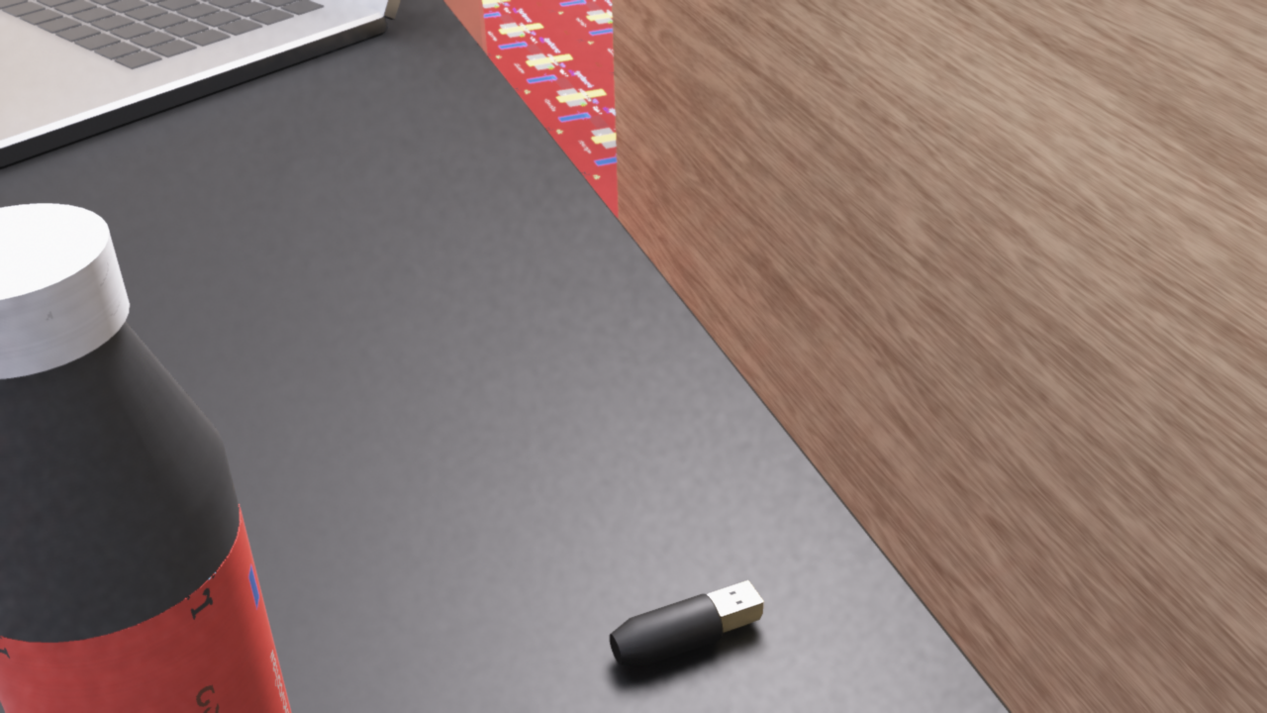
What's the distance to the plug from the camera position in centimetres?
about 31 cm
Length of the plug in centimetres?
about 3.9 cm
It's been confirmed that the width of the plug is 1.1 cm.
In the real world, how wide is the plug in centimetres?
1.1 cm
